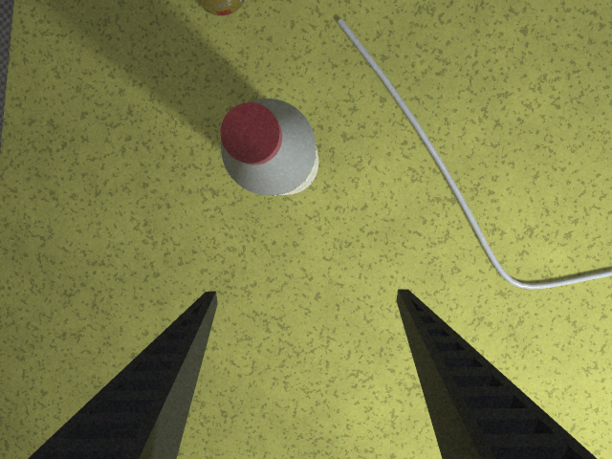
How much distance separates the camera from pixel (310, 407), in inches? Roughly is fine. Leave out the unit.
16
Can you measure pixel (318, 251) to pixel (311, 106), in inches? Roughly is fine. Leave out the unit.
6
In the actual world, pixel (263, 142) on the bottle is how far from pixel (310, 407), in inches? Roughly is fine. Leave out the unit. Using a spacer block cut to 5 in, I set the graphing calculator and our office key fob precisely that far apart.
13
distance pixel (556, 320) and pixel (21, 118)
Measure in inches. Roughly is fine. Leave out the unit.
23
